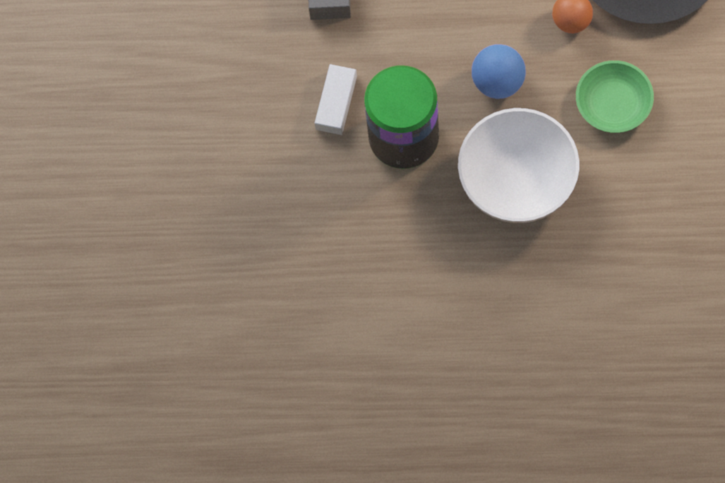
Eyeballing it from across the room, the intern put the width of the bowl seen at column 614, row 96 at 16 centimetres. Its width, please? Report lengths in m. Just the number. 0.08
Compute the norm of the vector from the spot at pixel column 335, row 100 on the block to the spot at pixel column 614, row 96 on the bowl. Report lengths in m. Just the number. 0.29
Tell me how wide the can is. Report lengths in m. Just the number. 0.07
